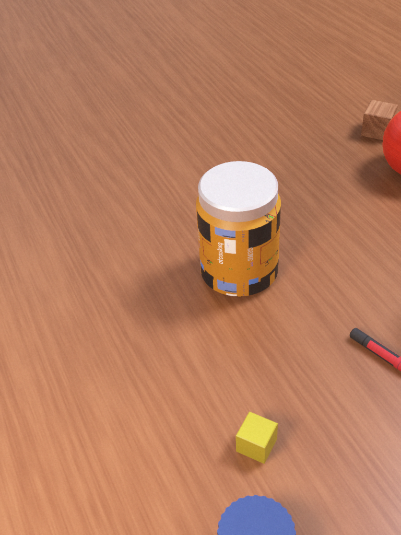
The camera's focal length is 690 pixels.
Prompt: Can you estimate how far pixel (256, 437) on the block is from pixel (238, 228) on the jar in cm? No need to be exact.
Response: approximately 17 centimetres

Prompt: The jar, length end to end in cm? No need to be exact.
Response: approximately 12 centimetres

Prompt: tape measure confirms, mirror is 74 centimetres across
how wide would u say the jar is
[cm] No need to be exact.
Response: approximately 7 centimetres

